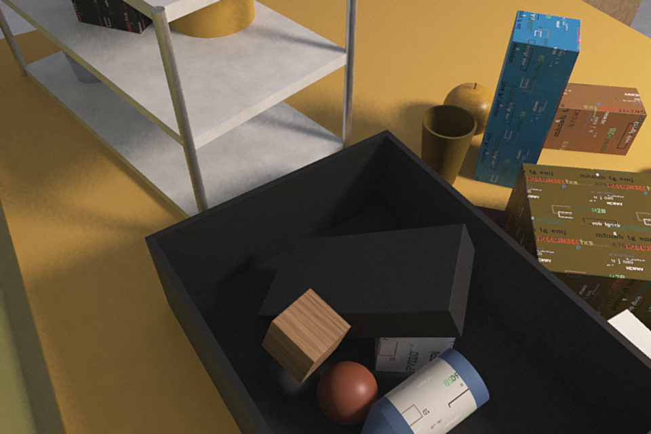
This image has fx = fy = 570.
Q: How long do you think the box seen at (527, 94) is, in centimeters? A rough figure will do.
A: 22 cm
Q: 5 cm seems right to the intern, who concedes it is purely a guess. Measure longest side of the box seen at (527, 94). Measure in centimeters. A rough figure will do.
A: 22 cm
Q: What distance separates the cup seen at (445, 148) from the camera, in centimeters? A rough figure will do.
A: 71 cm
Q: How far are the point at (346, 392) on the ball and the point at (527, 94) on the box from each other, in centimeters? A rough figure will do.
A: 40 cm
